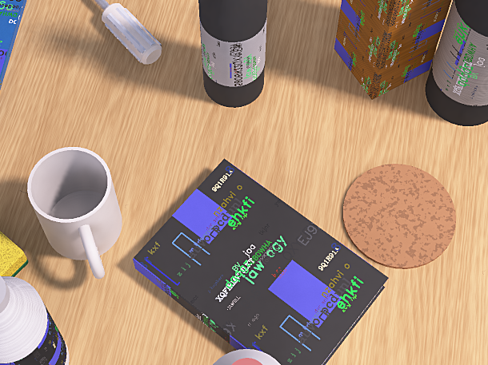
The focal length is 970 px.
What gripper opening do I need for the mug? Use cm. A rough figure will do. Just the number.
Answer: 7
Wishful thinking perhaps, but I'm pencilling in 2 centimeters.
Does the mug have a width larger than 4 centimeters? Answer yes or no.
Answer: Yes.
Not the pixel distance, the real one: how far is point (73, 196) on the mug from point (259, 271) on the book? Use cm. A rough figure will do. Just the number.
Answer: 19
